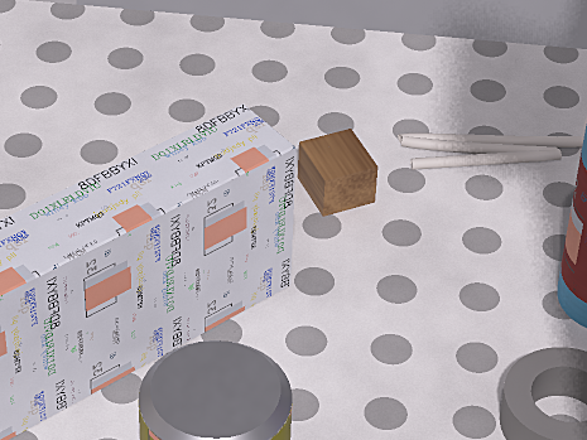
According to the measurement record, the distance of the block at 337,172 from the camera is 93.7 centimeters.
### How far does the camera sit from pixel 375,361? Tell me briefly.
It's 87.6 centimeters away.

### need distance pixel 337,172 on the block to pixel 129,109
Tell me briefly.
Straight line: 13.7 centimeters.

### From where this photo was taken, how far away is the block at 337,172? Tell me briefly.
Based on your figure, 93.7 centimeters.

